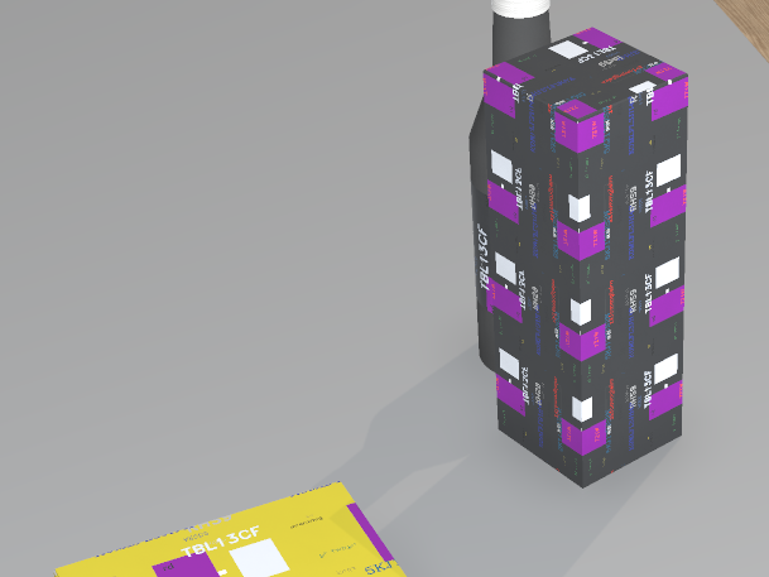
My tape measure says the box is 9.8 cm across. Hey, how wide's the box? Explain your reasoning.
Real span ≈ 9.8 cm (given)
So the width is 9.8 cm.
